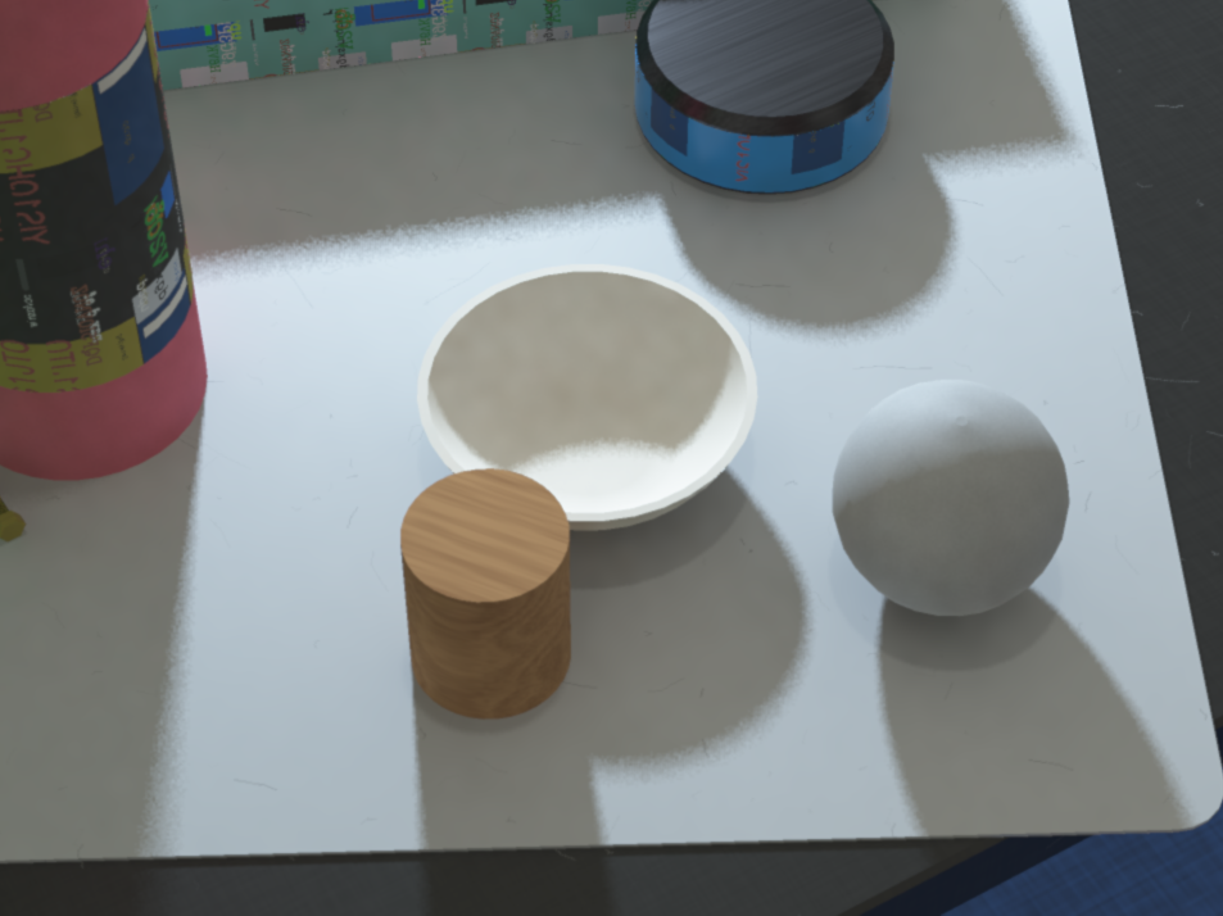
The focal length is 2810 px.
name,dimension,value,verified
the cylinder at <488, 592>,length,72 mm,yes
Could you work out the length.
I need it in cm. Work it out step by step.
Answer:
Actual span = 7.2 cm (from the question)
There's nothing to calculate: the length is 7.2 cm.
